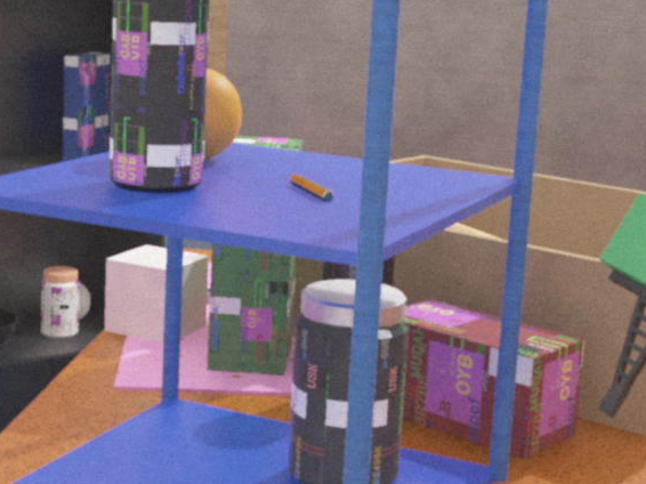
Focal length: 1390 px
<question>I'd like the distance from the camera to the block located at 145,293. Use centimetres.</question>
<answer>Approximately 116.6 cm.</answer>
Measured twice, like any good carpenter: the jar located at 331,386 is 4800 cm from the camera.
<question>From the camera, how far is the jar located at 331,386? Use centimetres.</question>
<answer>4800 cm can't be right. It looks like about 84.6 cm.</answer>
